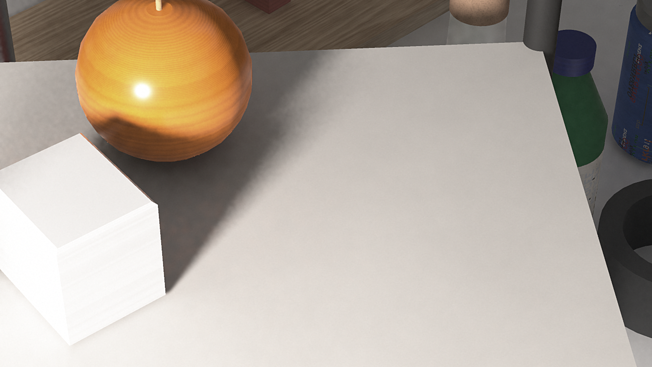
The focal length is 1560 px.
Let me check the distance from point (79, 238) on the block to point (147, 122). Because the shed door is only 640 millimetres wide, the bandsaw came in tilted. About 79 millimetres.
